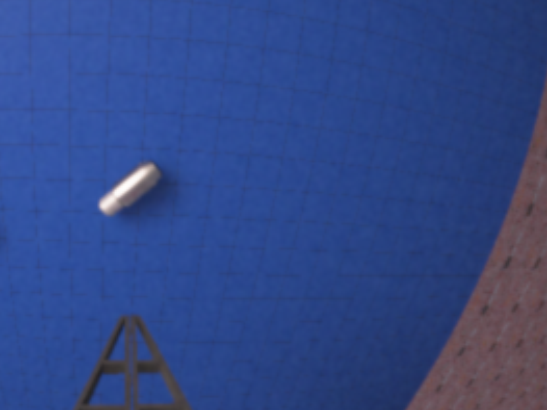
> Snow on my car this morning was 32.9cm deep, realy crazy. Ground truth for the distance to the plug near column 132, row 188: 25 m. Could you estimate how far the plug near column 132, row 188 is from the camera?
25 m can't be right. It looks like about 24.6cm.
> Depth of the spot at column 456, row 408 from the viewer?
240cm
